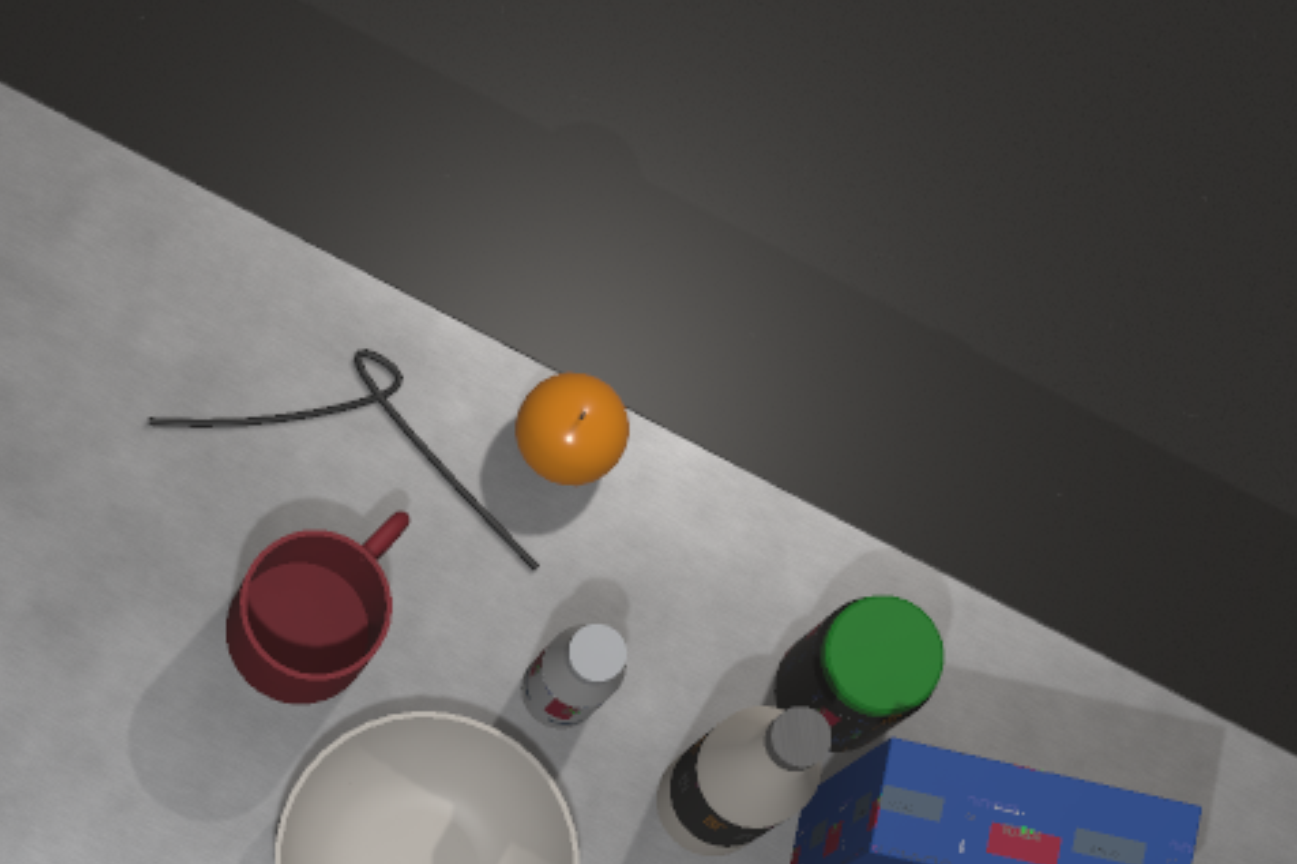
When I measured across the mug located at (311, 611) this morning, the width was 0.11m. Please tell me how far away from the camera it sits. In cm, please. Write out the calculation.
Actual size ≈ 11.0 cm (your figure)
Opposite edges: (240, 588), (390, 615)
Size in pixels = √((390 - 240)² + (615 - 588)²) = 152 px
Focal length ≈ 4970 px
Distance = focal length · actual size / size in pixels = 4970 · 11.0 / 152 = 359.7 cm
